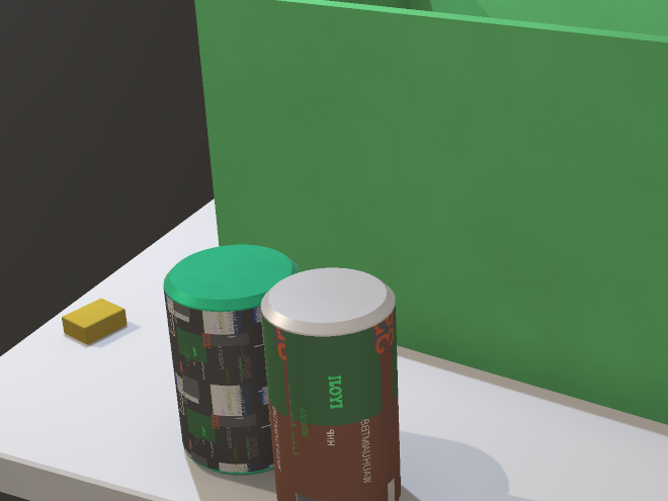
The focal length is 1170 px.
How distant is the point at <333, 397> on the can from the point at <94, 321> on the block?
The straight-line distance between the point at <94, 321> on the block and the point at <333, 397> on the can is 280 millimetres.
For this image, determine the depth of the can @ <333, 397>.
In camera coordinates, the can @ <333, 397> has a depth of 561 millimetres.
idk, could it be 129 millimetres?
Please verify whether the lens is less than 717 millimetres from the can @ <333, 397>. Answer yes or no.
yes
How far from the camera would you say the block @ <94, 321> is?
The depth of the block @ <94, 321> is 789 millimetres.
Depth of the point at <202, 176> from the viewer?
The scene depth at the point at <202, 176> is 1491 millimetres.
